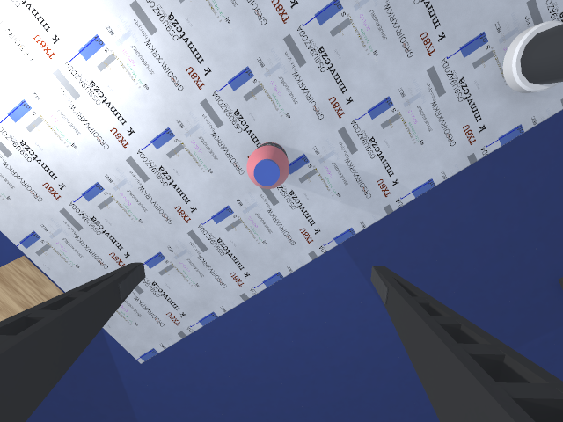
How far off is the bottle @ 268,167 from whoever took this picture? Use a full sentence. Relative to the camera, the bottle @ 268,167 sits at a depth of 12.4 in.
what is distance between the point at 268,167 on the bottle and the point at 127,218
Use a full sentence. As the crow flies, the point at 268,167 on the bottle to the point at 127,218 is 11.9 in.
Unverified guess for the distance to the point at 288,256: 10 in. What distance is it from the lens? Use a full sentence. Relative to the camera, the point at 288,256 sits at a depth of 19.6 in.
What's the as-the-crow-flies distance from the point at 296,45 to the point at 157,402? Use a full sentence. From the point at 296,45 to the point at 157,402 it is 88.6 in.
